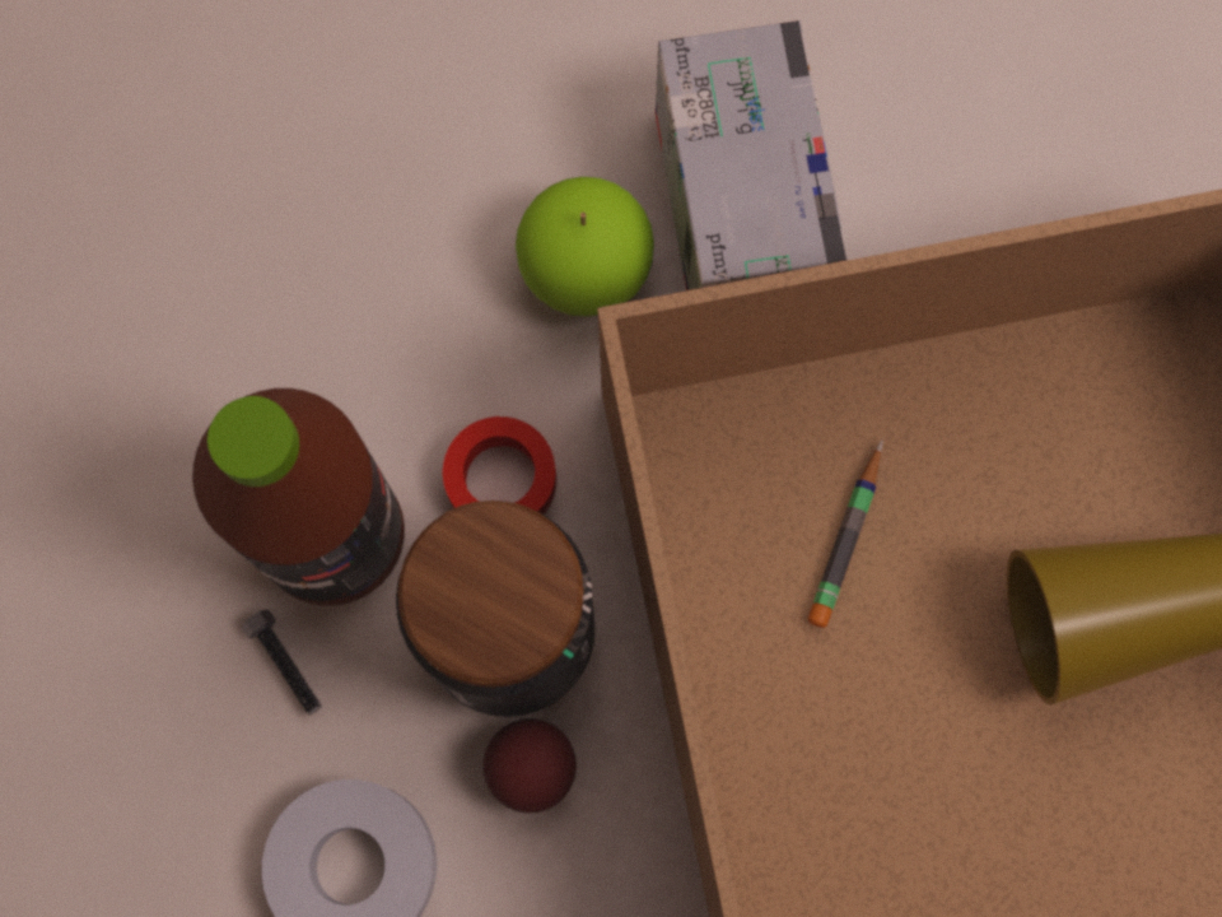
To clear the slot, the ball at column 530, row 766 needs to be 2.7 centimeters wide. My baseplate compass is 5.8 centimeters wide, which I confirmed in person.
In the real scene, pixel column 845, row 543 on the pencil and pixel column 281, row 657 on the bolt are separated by 25.3 centimeters, point to point.
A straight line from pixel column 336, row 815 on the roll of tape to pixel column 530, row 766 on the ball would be 8.7 centimeters long.
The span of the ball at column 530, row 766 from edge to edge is 3.8 centimeters.
